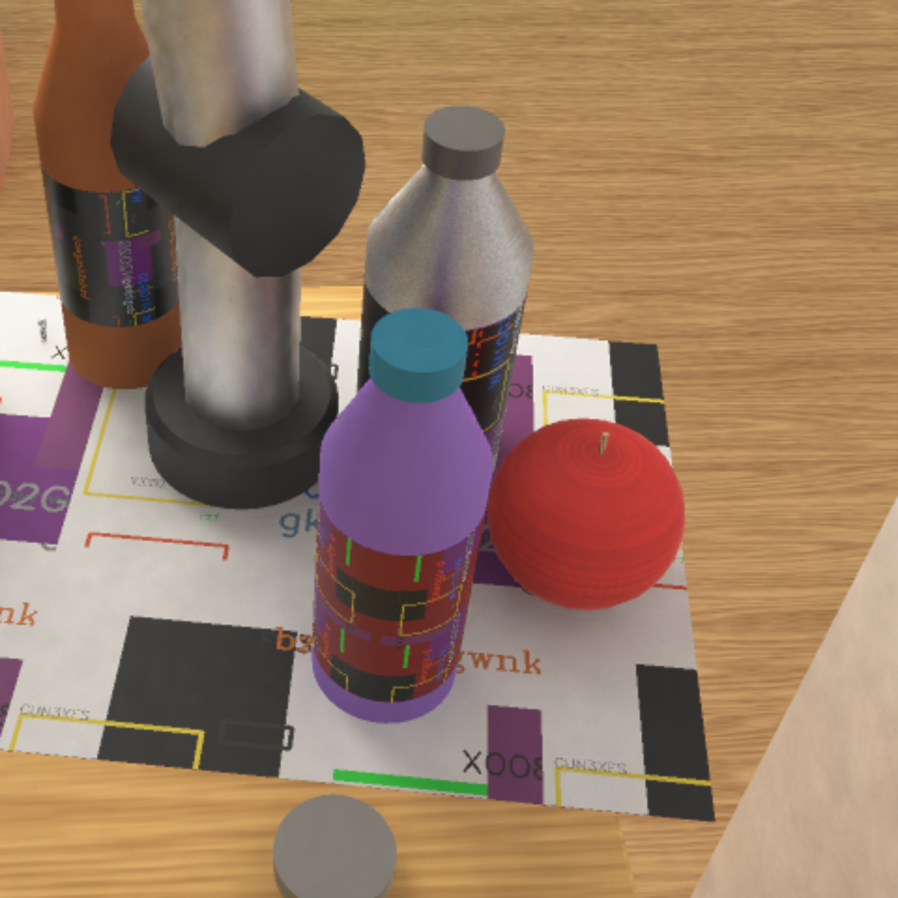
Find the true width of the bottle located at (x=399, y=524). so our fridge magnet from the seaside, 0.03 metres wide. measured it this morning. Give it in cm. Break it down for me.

Distance from the camera ≈ 45.2 cm
Edge pixels: (319, 511), (483, 520)
Size in pixels = √((483 - 319)² + (520 - 511)²) = 164 px
Focal length ≈ 1330 px
Real size = distance from the camera × size in pixels / focal length = 45.2 × 164 / 1330 = 5.6 cm
